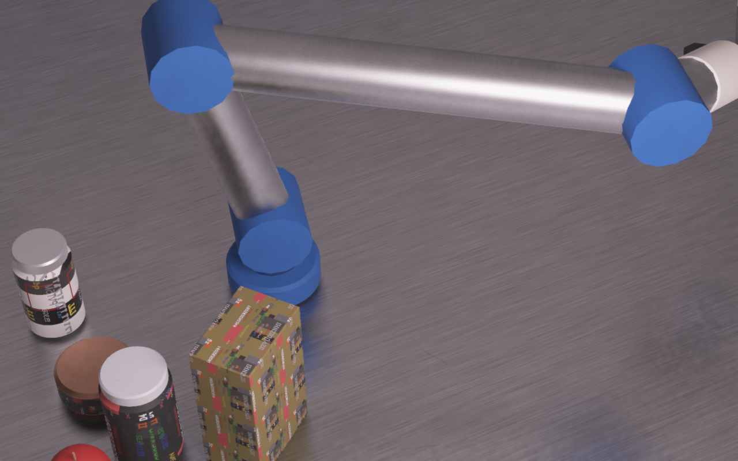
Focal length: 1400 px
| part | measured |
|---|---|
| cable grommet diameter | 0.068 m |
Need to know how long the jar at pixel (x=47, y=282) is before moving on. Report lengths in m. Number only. 0.12
